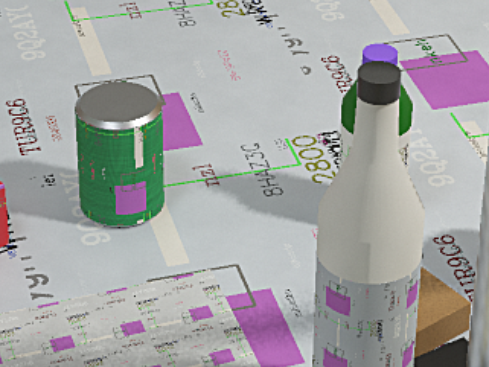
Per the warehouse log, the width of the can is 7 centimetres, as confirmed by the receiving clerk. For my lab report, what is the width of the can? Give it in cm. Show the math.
Physical size = 7.0 cm, as given
There's nothing to calculate: the width is 7.0 cm.
